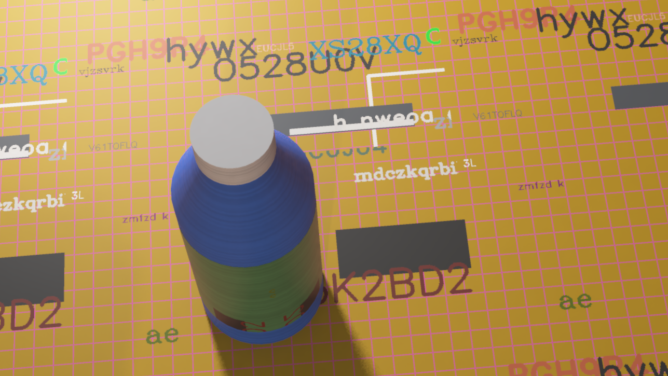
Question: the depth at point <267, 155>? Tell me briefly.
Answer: Depth: 0.475 metres.

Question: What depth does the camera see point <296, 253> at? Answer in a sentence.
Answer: It's about 0.524 metres away.

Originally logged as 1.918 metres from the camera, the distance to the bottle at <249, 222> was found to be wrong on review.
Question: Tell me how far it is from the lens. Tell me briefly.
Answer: Around 0.494 metres.

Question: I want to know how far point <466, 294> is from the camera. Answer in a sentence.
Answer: It's about 0.598 metres away.

